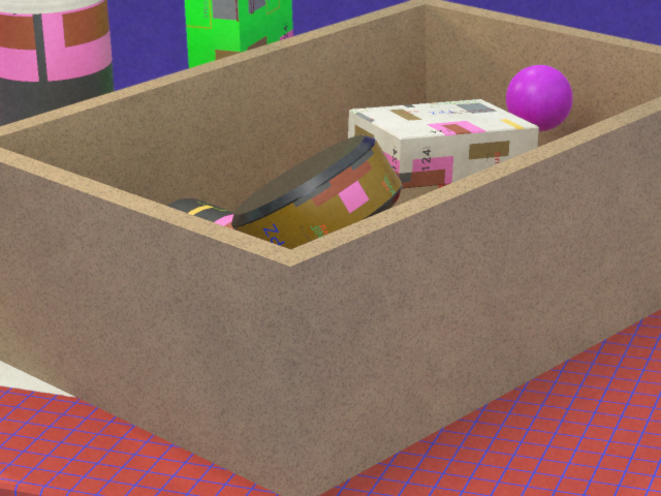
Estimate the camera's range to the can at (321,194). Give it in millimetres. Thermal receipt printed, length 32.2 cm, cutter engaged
884
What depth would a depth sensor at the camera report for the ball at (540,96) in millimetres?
1074
